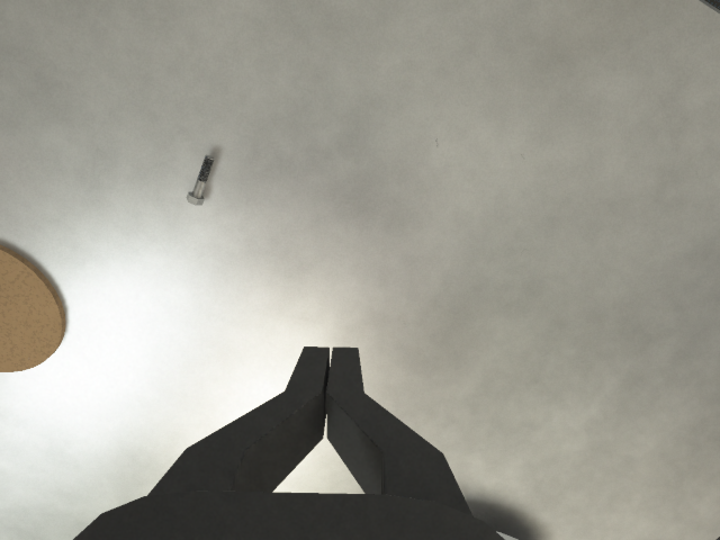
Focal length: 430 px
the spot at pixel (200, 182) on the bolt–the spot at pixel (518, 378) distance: 0.231 m
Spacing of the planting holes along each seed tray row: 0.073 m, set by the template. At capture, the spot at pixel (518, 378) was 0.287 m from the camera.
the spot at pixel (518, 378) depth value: 0.287 m
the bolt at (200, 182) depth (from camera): 0.224 m
